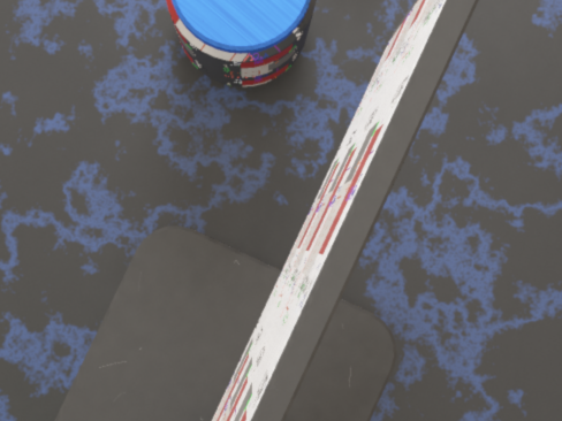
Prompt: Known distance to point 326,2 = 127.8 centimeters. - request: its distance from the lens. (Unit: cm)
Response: 127.8 cm

